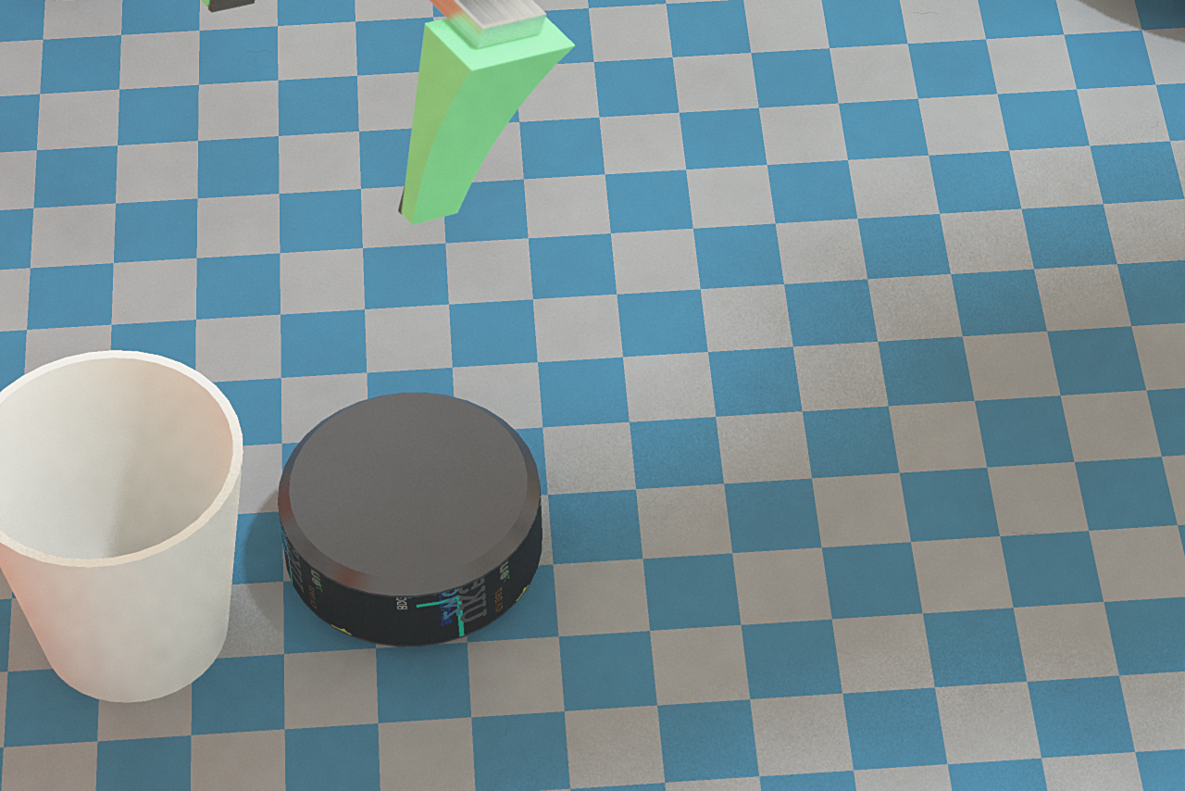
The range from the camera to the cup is 1.094 m.
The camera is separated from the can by 1.08 m.
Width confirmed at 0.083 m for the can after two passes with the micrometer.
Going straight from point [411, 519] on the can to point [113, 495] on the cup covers 0.098 m.
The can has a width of 0.083 m.
